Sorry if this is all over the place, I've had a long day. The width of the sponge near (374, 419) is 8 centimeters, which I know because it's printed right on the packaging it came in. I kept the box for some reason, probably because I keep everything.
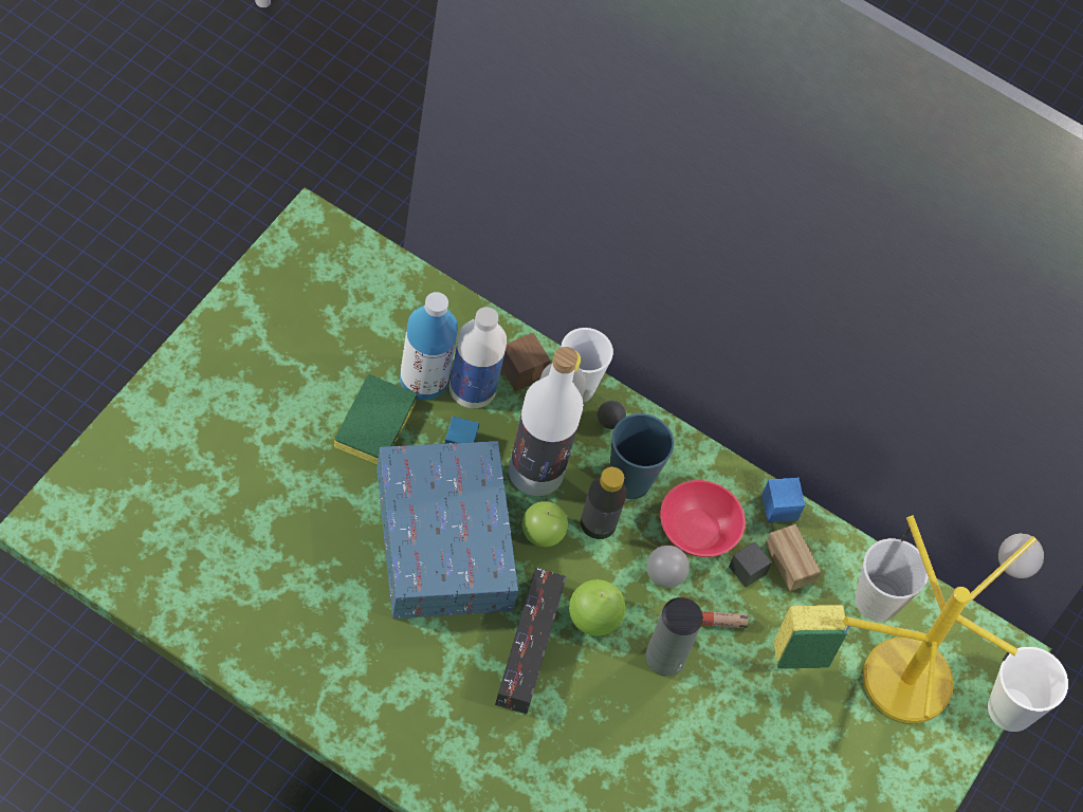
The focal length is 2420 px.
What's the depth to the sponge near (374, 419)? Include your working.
Physical size = 8.0 cm (your figure)
Edge pixels: (350, 407), (400, 432)
Size in pixels = sqrt((400 - 350)^2 + (432 - 407)^2) = 56 px
Distance = focal length * physical size / size in pixels = 2420 * 8.0 / 56 = 345.7 cm
